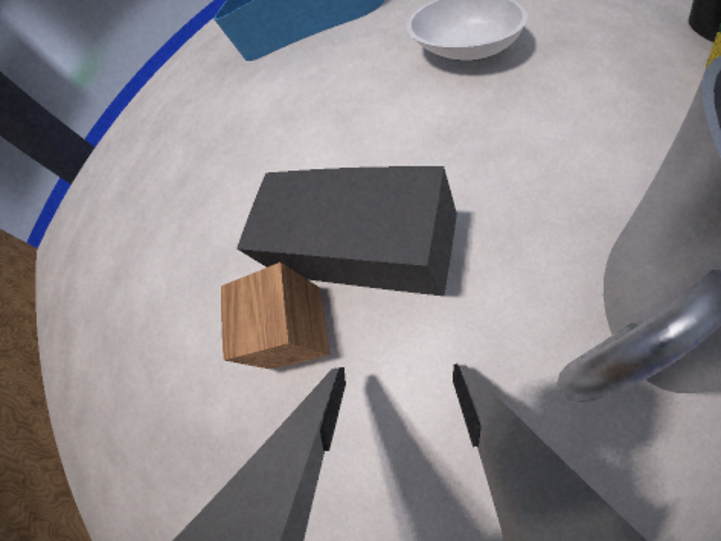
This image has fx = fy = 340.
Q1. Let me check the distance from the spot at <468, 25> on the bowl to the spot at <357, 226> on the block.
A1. Around 18.7 cm.

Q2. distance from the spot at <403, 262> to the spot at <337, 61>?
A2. Around 20.2 cm.

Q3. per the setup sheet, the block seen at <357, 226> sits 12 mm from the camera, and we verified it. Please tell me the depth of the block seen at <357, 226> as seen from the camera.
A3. 12 mm can't be right. It looks like about 12.2 cm.

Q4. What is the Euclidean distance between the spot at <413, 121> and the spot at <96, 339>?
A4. Around 30.5 cm.

